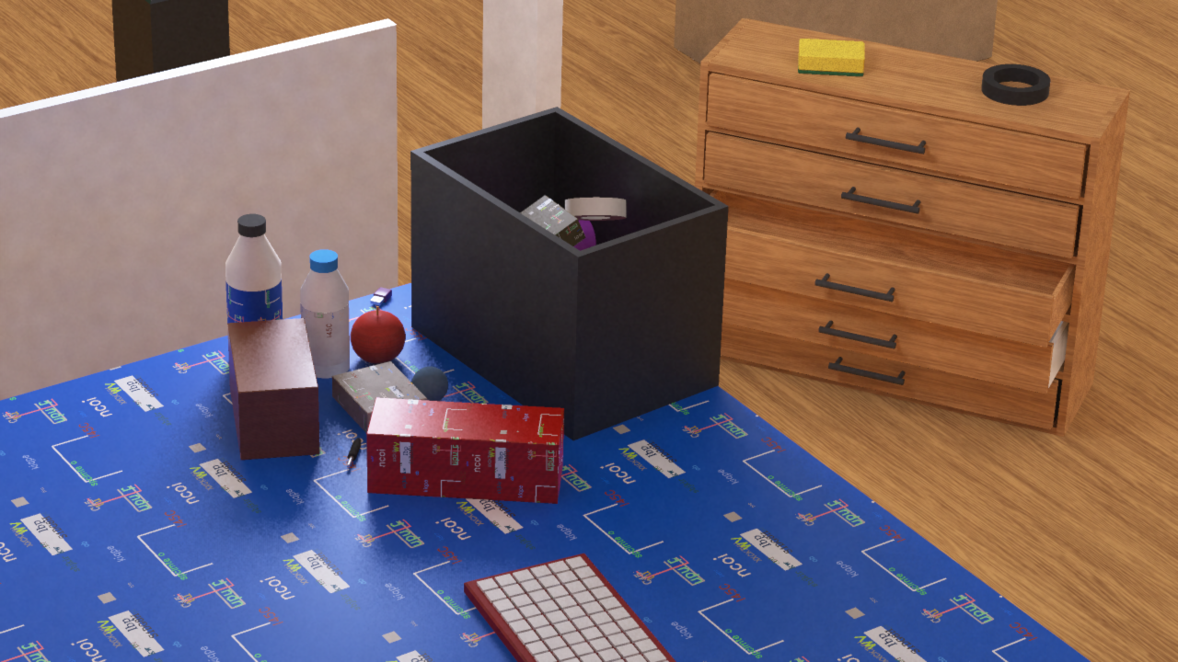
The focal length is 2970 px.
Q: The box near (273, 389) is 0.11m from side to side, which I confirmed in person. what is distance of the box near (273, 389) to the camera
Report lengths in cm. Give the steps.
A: Real size ≈ 11.0 cm (from the question)
Edge pixels: (230, 392), (317, 385)
Size in the image = sqrt((317 - 230)^2 + (392 - 385)^2) = 87 px
Distance = focal length * real size / size in the image = 2970 * 11.0 / 87 = 375.5 cm
